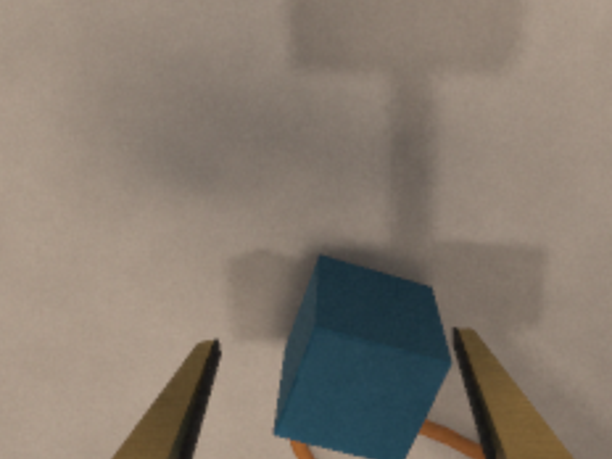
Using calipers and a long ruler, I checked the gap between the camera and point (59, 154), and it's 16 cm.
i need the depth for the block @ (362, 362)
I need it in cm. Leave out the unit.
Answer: 14
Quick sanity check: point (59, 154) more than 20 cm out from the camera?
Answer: no
